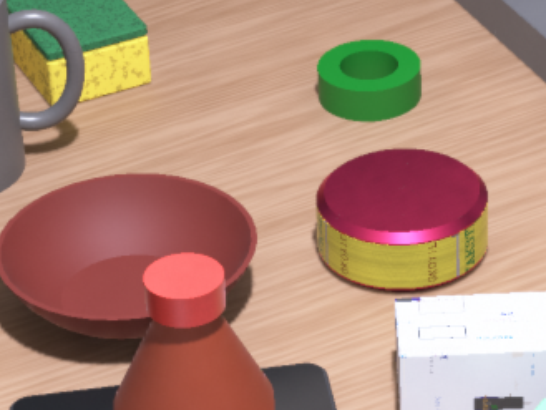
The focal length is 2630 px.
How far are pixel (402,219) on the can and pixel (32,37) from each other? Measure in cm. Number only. 27.7
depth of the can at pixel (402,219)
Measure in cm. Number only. 128.1
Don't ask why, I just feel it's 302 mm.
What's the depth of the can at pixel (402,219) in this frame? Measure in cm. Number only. 128.1
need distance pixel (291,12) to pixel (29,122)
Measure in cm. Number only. 21
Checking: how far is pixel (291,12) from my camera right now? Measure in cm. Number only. 153.4
